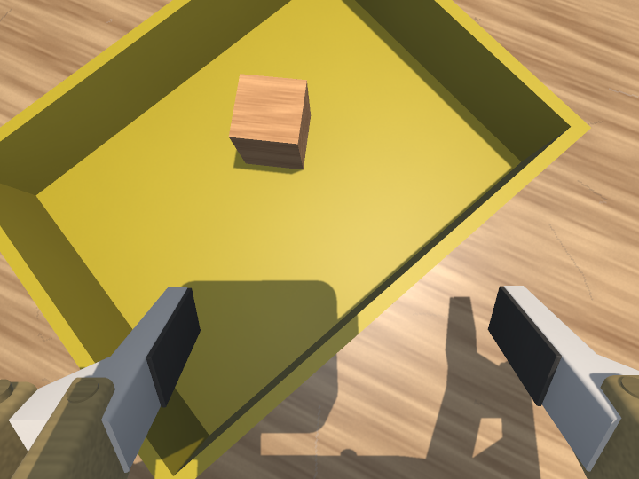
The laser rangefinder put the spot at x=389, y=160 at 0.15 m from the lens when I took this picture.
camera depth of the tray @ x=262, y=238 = 0.146 m
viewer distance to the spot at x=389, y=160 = 0.15 m
